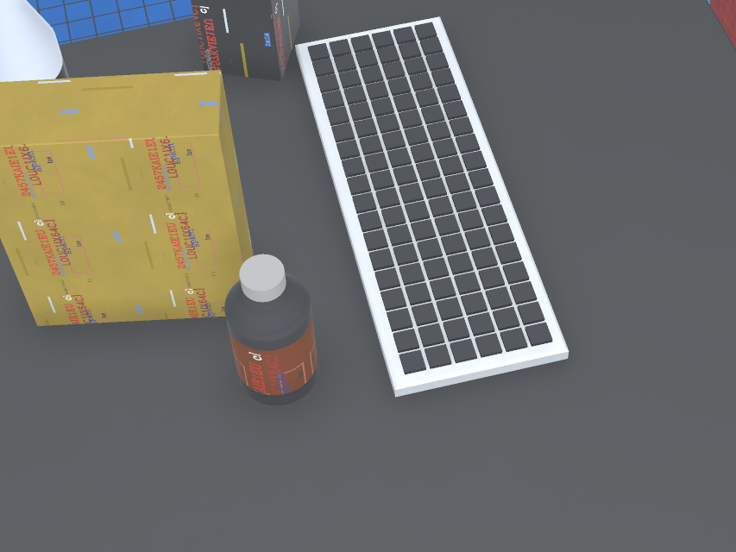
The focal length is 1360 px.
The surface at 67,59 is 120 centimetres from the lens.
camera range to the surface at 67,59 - 120 centimetres.
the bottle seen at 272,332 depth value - 92 centimetres.
